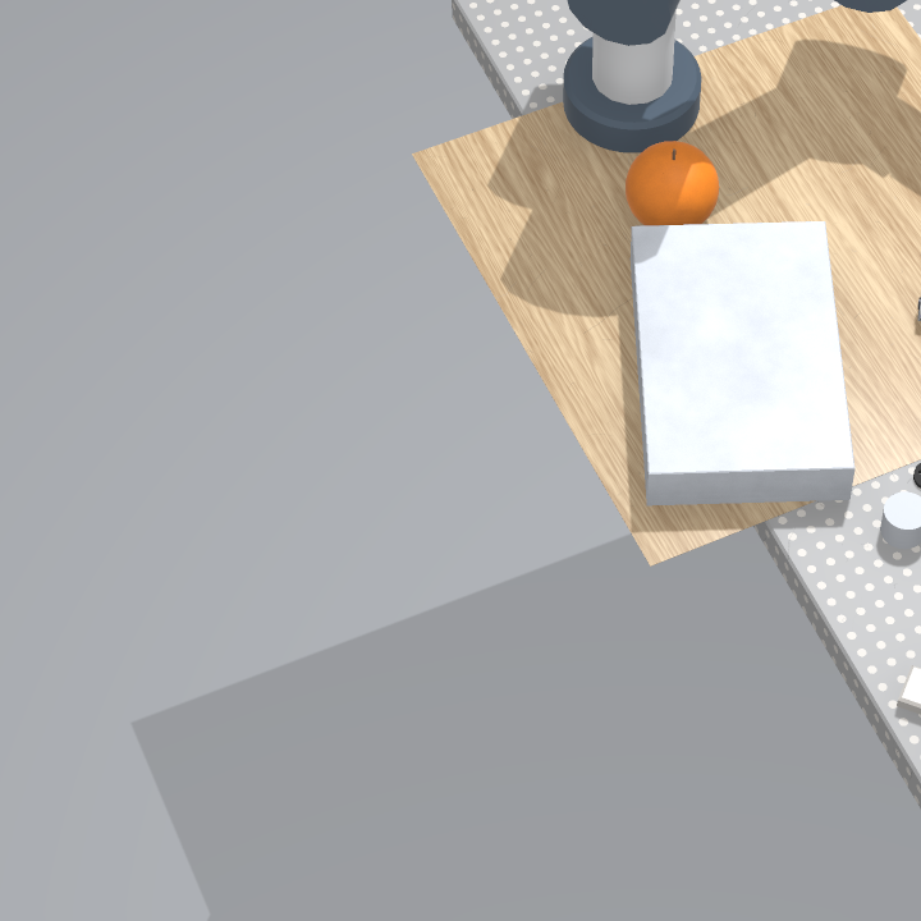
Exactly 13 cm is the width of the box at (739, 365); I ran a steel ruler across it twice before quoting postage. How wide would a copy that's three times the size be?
39 cm
